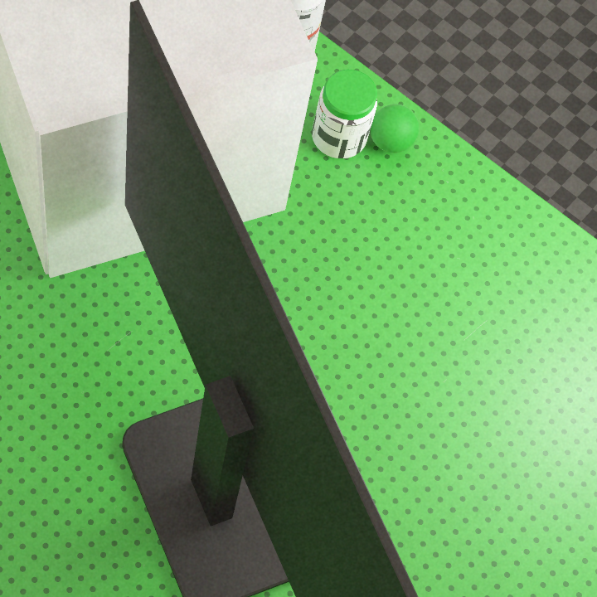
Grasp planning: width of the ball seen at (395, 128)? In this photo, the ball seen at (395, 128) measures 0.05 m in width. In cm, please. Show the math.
Real size ≈ 5.0 cm (as stated)
There's nothing to calculate: the width is 5.0 cm.
